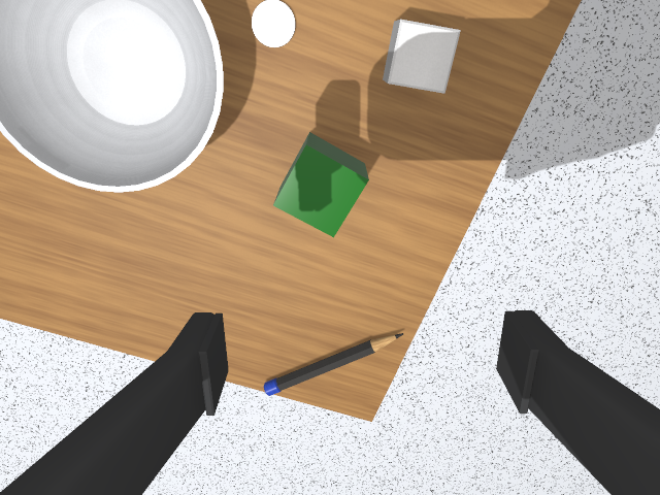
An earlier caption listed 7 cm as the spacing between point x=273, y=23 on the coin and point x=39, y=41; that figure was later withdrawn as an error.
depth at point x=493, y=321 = 31 cm
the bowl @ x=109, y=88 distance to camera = 25 cm
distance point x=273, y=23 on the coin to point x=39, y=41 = 12 cm
